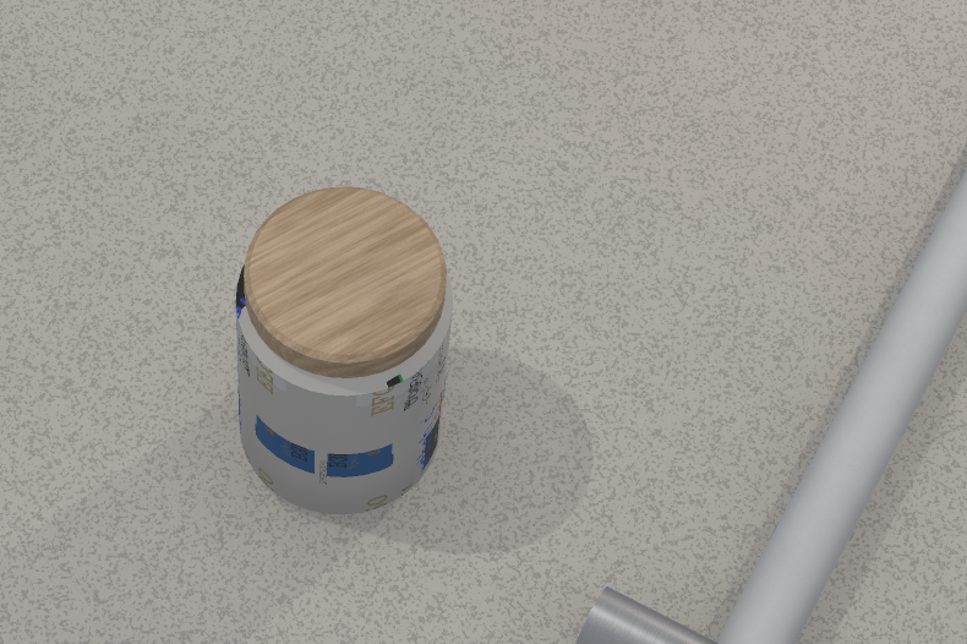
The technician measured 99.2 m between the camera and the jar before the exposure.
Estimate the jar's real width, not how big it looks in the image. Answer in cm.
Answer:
Just about 7.2 centimeters.
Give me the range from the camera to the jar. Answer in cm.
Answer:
99.2 m can't be right. It looks like about 99.2 centimeters.
